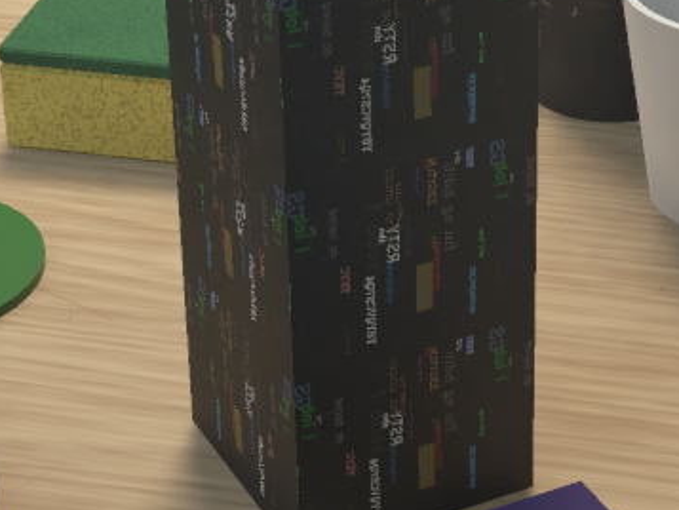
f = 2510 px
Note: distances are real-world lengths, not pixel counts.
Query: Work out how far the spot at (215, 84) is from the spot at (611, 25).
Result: Roughly 10.2 inches
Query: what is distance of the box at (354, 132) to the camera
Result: Roughly 24.5 inches
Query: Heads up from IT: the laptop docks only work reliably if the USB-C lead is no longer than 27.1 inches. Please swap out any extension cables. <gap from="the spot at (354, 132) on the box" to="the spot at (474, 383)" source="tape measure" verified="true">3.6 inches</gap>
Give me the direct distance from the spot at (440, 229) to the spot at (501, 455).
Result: Roughly 3.1 inches
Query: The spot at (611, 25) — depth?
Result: Roughly 34.1 inches
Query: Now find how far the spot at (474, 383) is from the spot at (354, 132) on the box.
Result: 3.6 inches
